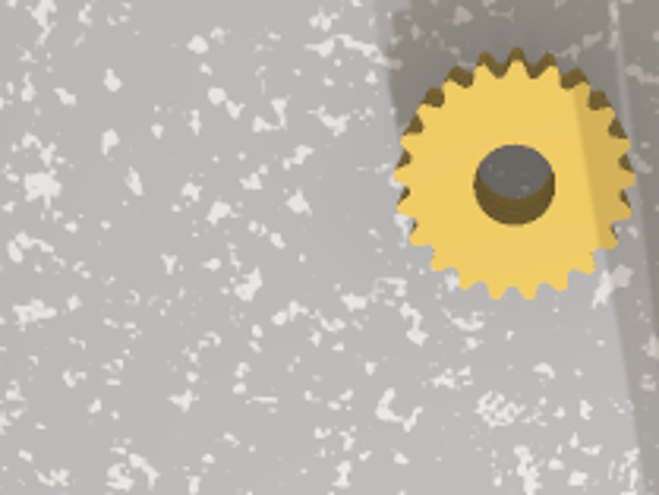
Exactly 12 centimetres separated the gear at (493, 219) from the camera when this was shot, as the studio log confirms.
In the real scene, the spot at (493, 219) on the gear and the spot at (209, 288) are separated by 4 centimetres, point to point.
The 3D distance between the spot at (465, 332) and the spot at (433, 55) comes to 3 centimetres.
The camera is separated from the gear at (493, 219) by 12 centimetres.
